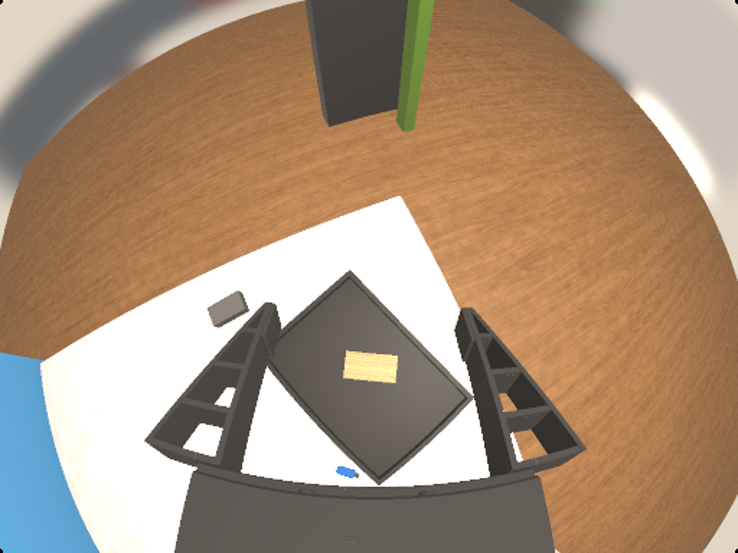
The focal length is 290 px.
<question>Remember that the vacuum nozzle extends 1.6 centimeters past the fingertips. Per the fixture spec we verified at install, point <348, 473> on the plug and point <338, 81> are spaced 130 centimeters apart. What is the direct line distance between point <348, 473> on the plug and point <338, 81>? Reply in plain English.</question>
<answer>You said it's 130 centimeters.</answer>
